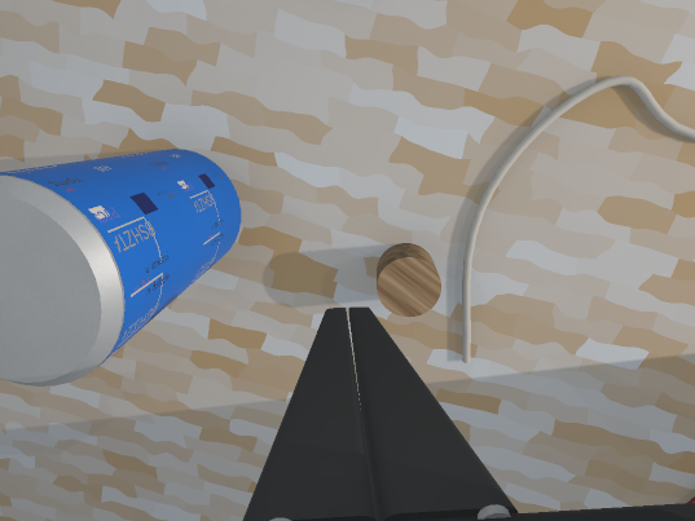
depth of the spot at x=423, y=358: 255 mm
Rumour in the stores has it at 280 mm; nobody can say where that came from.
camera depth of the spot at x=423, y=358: 255 mm
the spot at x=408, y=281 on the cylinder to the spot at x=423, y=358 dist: 64 mm
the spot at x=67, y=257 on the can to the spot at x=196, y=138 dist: 126 mm
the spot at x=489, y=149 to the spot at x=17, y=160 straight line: 255 mm
